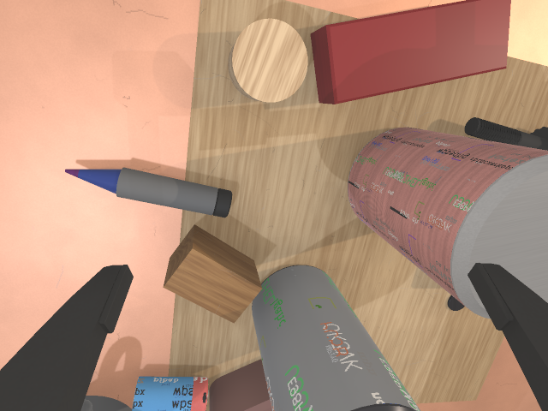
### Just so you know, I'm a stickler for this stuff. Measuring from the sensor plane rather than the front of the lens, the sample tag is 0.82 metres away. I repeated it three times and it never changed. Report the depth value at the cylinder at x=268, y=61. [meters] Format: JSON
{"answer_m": 0.16}

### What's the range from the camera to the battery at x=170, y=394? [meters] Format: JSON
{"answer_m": 0.228}

